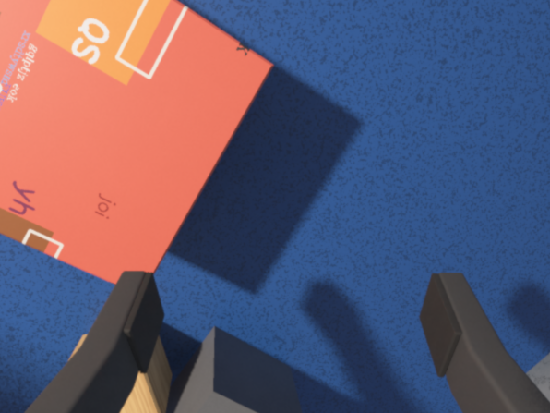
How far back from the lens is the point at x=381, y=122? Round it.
21 centimetres.
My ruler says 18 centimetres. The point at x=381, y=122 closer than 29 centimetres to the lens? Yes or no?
Yes.
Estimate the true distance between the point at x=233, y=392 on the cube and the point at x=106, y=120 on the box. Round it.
11 centimetres.
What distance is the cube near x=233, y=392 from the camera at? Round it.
16 centimetres.
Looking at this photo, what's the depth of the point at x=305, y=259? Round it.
19 centimetres.
